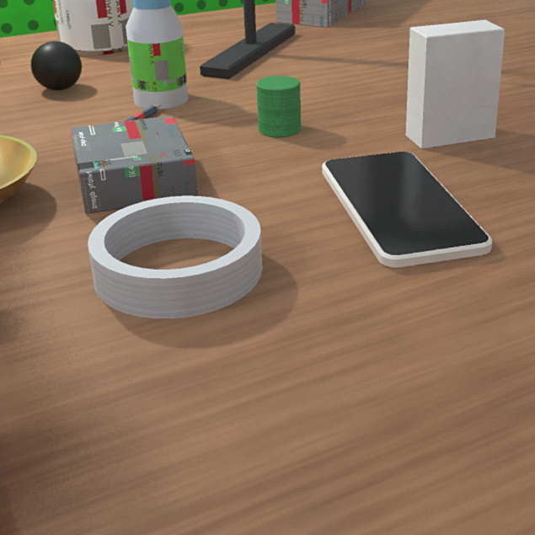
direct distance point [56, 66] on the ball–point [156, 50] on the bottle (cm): 10.1
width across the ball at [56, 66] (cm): 4.2
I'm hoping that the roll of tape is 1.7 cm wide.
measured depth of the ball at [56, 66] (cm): 71.9
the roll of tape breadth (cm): 8.7
